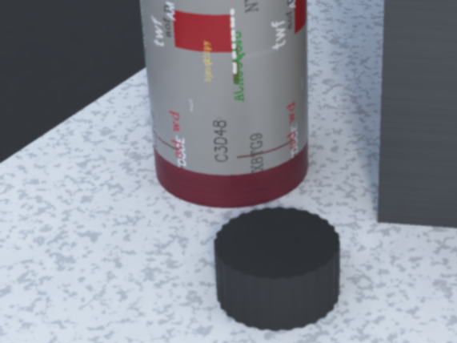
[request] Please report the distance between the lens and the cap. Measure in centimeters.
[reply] 40.4 cm.
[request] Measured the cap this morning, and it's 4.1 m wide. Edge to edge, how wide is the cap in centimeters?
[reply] That 4.1 m doesn't fit this picture. I'd estimate 4.1 cm.
